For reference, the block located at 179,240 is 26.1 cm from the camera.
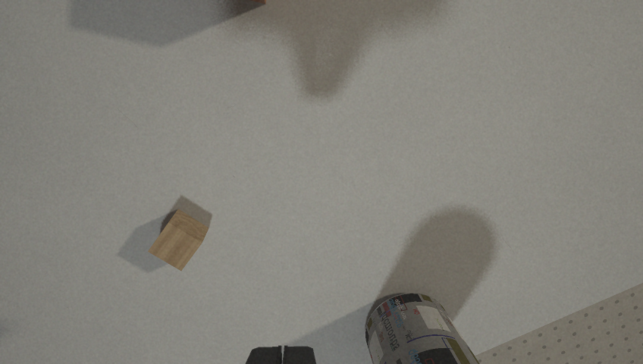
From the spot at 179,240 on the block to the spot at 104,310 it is 9.8 cm.
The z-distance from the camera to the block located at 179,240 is 26.1 cm.
